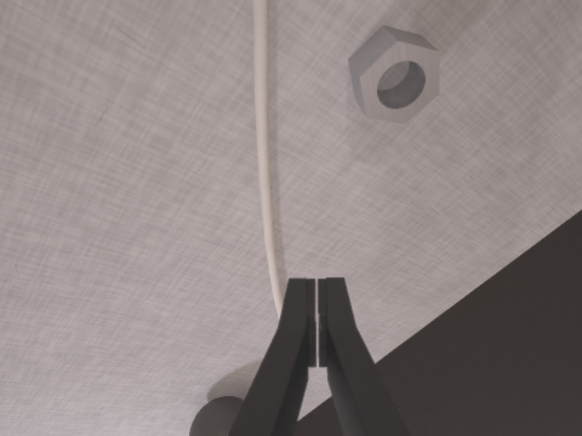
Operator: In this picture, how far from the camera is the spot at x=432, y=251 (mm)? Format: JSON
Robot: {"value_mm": 270}
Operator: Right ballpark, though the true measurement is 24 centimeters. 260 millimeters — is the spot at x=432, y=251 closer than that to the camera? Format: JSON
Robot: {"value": true}
